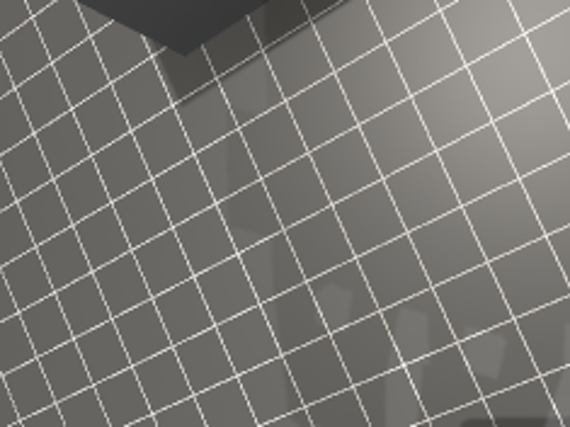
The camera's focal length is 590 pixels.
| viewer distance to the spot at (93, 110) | 20.1 cm |
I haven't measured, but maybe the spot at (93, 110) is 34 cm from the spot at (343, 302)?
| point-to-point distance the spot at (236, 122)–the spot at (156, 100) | 2.8 cm |
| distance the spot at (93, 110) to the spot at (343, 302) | 10 cm |
